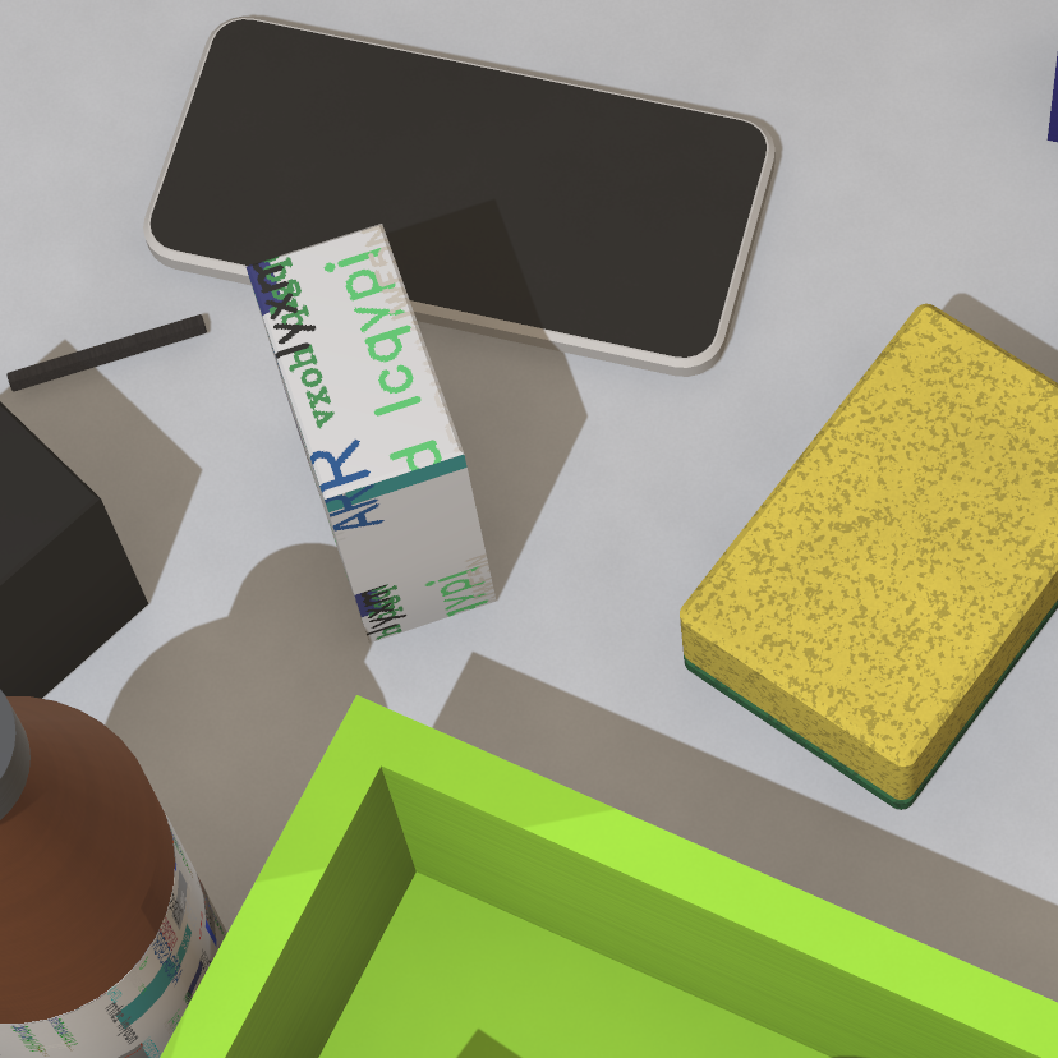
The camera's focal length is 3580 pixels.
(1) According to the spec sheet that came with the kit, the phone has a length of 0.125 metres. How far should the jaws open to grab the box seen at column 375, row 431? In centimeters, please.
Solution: 2.7 cm.
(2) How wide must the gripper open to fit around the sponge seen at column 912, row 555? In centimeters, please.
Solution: 5.8 cm.
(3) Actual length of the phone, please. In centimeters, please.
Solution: 12.5 cm.
